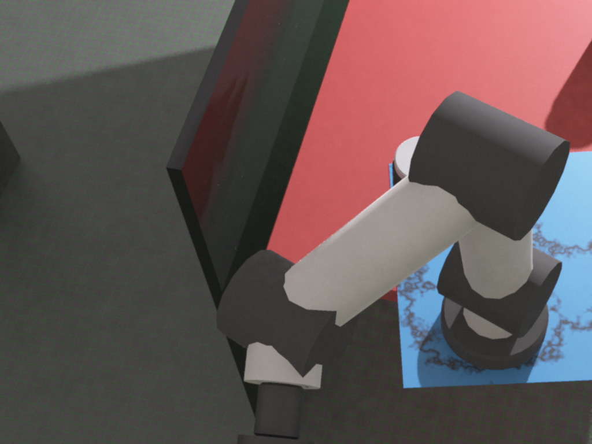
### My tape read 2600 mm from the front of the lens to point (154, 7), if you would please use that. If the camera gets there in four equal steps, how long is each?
650 mm

